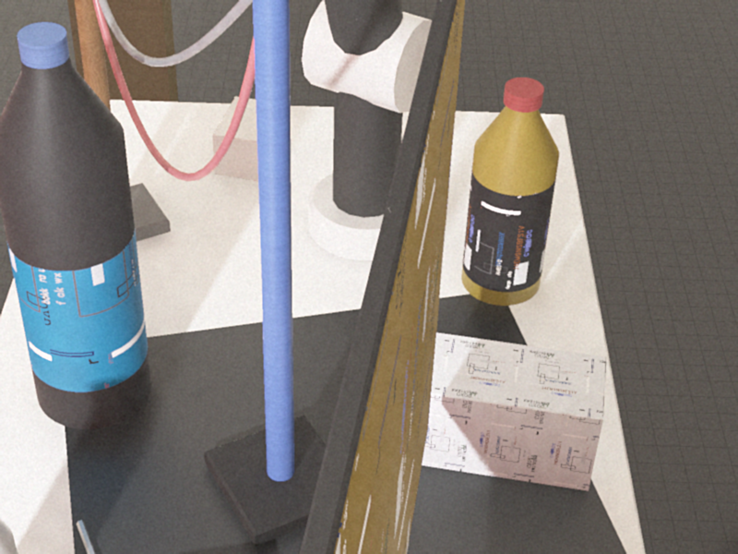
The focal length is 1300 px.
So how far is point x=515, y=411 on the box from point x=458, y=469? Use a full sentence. From point x=515, y=411 on the box to point x=458, y=469 it is 7.7 centimetres.
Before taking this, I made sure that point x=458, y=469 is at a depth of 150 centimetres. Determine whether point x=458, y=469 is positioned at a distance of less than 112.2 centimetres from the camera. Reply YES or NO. NO
